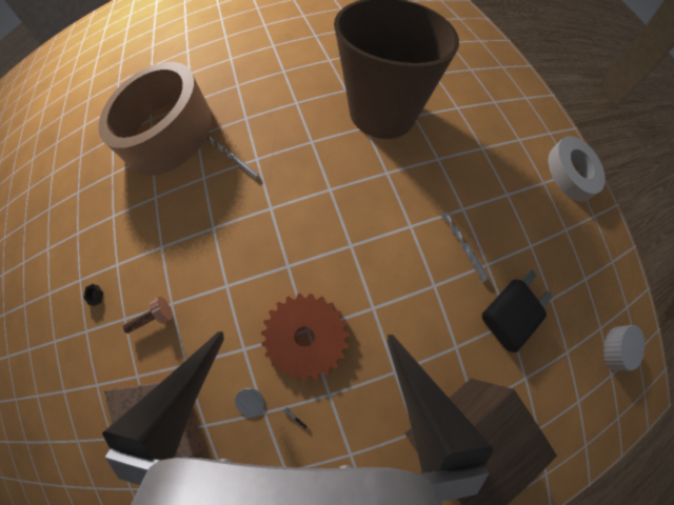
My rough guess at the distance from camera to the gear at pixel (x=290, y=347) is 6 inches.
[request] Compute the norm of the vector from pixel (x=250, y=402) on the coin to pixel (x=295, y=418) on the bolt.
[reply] That's roughly 1.3 inches.
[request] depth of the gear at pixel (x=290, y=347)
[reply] 7.9 inches or so.
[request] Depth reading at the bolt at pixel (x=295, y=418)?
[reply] Somewhere near 7.6 inches.
